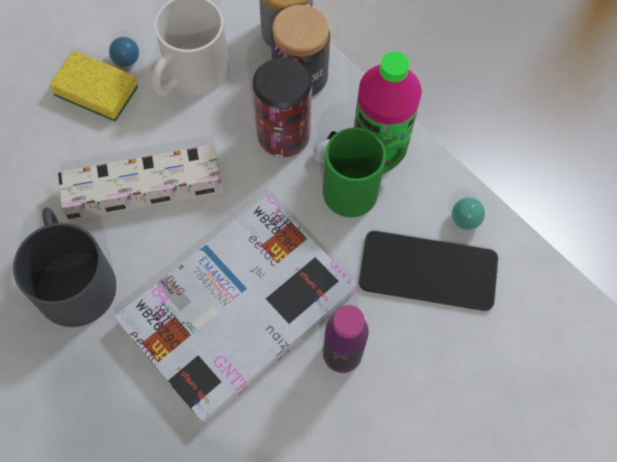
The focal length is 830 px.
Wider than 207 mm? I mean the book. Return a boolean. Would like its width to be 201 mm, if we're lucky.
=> False
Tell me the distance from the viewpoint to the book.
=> About 917 mm from the camera.
